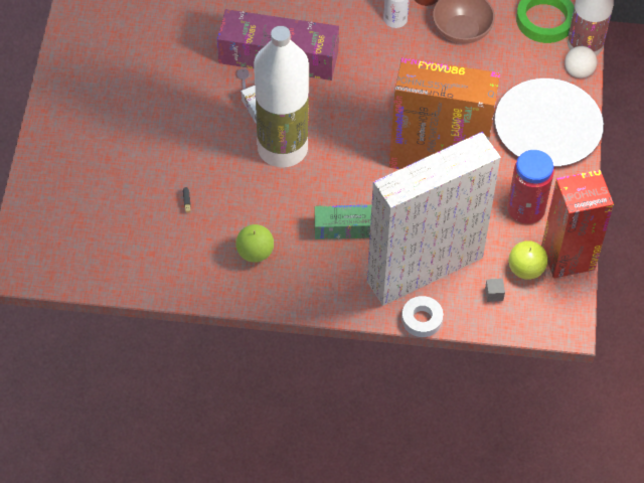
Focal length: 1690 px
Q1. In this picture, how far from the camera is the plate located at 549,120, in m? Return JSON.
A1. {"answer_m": 2.97}

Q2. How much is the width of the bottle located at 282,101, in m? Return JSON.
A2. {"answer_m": 0.08}

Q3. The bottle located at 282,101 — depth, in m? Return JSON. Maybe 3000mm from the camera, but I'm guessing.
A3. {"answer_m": 2.76}

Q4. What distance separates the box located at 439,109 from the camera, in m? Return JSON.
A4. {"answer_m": 2.75}

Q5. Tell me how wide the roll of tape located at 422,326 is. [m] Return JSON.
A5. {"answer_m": 0.06}

